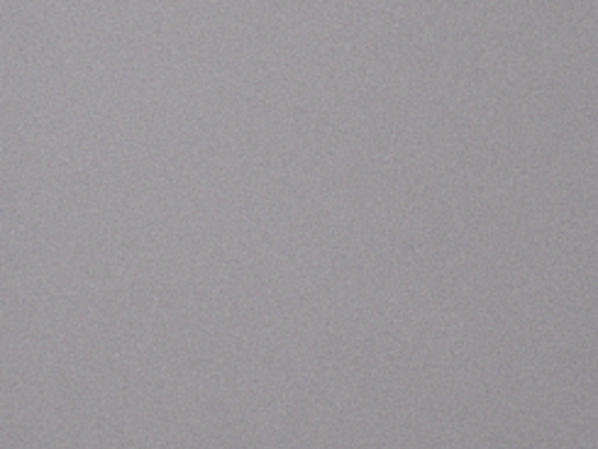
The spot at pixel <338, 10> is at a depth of 0.17 meters.
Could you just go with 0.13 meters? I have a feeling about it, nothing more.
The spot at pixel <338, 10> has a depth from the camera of 0.17 meters.
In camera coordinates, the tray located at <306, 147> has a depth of 0.17 meters.
